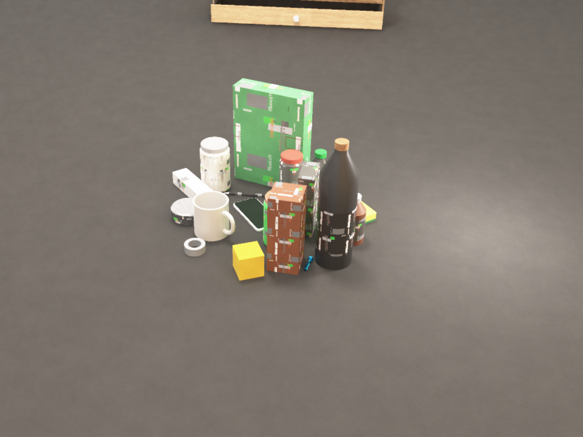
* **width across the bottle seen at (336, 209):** 0.09 metres
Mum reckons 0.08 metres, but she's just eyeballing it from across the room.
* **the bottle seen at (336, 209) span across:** 0.09 metres
